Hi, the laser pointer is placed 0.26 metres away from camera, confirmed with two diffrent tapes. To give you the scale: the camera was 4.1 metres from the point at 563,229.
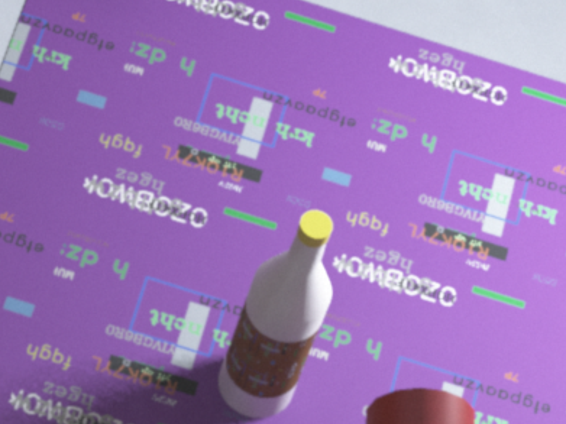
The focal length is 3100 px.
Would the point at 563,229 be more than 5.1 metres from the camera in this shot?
No.

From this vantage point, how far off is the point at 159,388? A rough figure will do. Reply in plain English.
The camera sees the point at 159,388 at a depth of 3.9 metres.

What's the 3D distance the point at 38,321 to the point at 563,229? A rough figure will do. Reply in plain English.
In the real scene, the point at 38,321 and the point at 563,229 are separated by 0.7 metres, point to point.

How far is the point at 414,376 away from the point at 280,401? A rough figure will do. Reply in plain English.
The Euclidean distance from the point at 414,376 to the point at 280,401 measures 0.2 metres.

